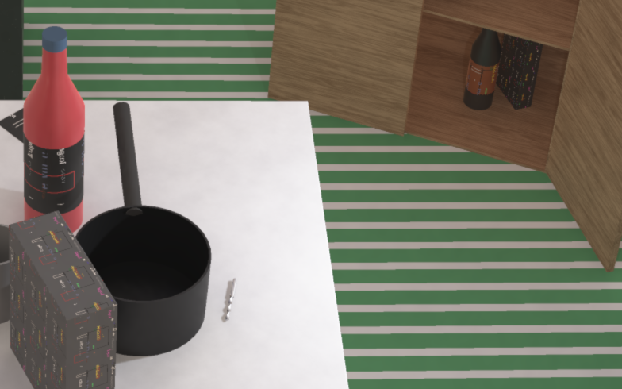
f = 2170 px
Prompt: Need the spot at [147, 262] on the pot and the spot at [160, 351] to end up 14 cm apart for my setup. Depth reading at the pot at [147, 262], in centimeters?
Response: 275 cm

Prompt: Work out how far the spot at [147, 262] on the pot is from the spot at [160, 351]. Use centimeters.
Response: 16 cm

